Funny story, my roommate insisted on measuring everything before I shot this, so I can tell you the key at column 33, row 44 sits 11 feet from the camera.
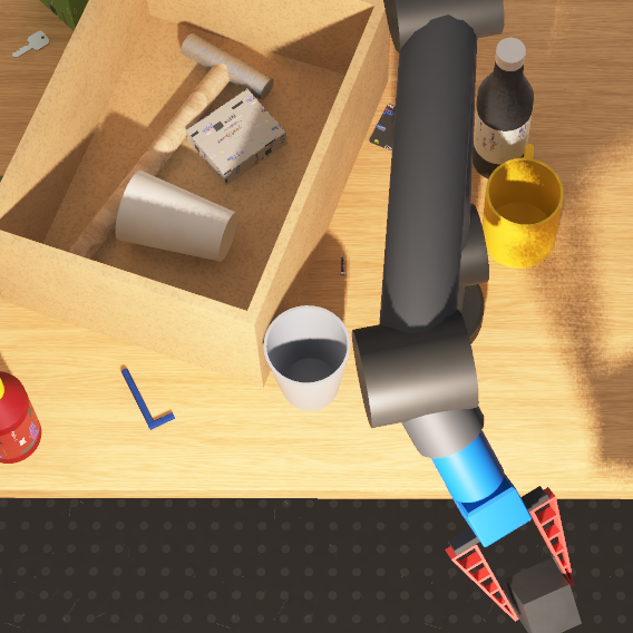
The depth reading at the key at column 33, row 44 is 11 feet.
